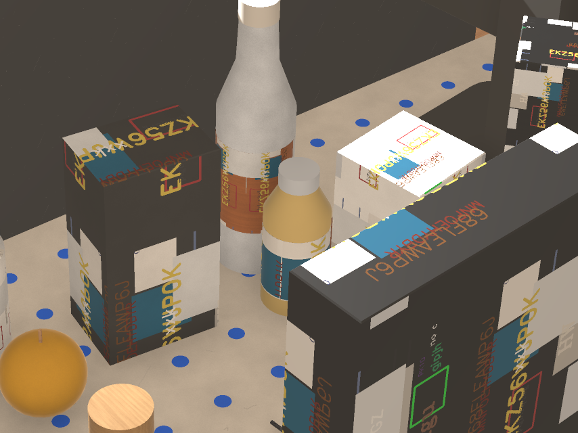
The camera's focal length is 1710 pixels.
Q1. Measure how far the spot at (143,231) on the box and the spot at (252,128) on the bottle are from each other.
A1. 12 centimetres.

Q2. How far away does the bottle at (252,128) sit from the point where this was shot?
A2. 124 centimetres.

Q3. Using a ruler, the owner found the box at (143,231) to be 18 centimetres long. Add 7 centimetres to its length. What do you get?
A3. 25 centimetres.

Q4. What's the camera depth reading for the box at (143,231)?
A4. 121 centimetres.

